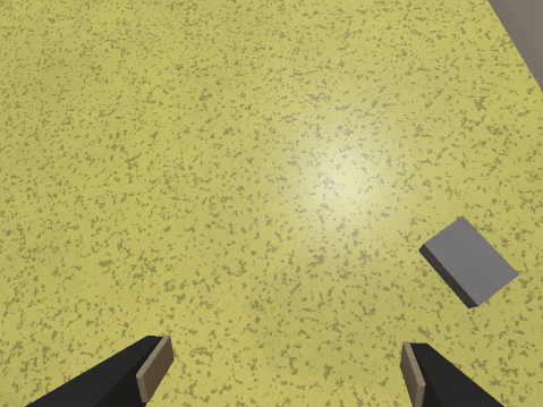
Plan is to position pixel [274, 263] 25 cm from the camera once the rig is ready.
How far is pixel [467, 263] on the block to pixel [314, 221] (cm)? 6.2 centimetres
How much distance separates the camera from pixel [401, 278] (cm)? 12.1 centimetres
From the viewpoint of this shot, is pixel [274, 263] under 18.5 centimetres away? yes
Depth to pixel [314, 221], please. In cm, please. 13.9 centimetres
